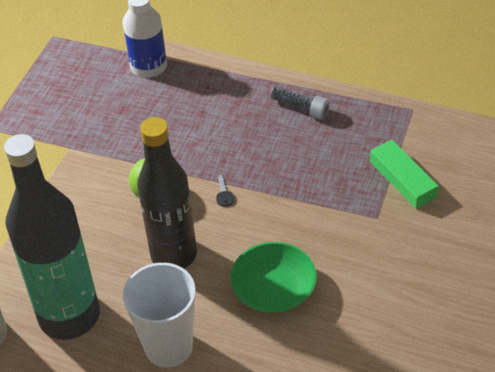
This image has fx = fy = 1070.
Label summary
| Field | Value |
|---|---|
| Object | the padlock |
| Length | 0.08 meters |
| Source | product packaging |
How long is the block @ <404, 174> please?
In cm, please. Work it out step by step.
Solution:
Distance from the camera ≈ 142.6 cm
Edges: (377, 146), (429, 200)
Size in pixels = √((429 - 377)² + (200 - 146)²) = 75 px
True size = distance from the camera · size in pixels / focal length = 142.6 · 75 / 1070 = 10.0 cm
